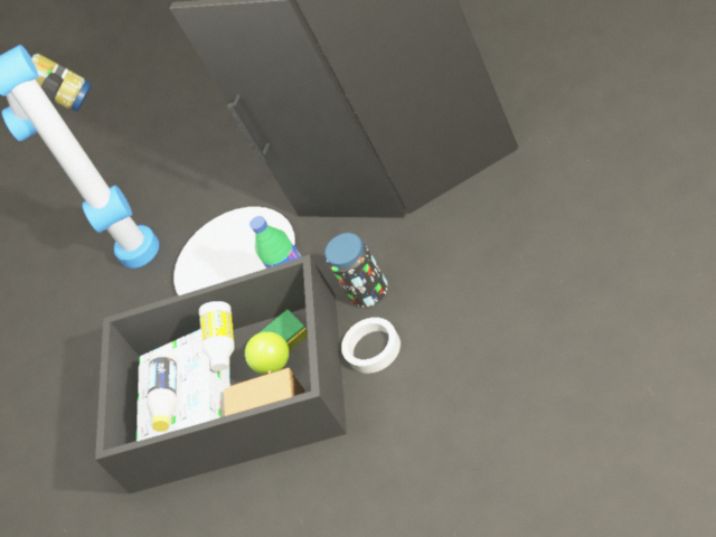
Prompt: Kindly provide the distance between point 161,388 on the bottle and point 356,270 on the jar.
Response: 0.38 m.

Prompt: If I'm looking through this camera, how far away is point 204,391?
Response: 2.36 m.

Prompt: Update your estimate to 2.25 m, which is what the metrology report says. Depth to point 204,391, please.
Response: 2.25 m.

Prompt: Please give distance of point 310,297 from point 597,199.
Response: 0.5 m.

